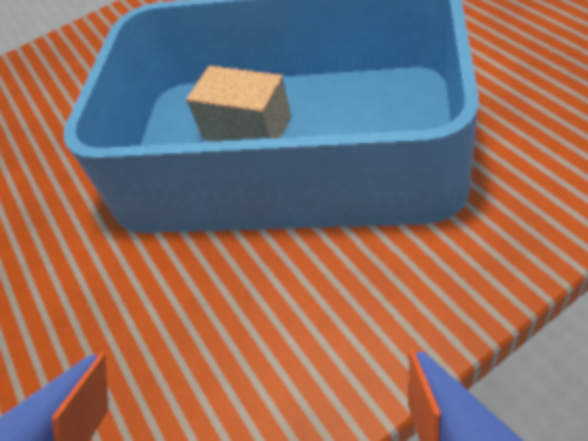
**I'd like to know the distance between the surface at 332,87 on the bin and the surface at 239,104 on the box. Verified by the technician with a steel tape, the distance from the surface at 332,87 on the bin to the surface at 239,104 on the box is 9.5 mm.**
Roughly 9.5 centimeters. The 9.5 mm figure must have the wrong number or unit.

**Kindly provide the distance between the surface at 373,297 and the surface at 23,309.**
22.8 centimeters

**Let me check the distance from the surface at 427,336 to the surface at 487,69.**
It comes to 23.5 centimeters.

